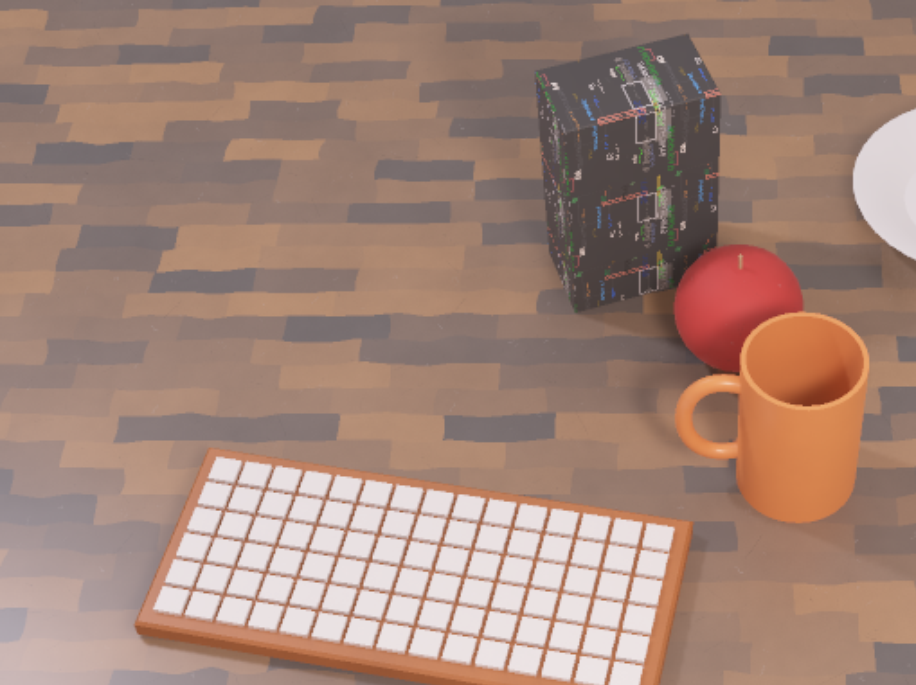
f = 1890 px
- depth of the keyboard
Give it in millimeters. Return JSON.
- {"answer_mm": 1081}
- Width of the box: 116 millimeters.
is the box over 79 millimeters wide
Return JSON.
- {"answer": true}
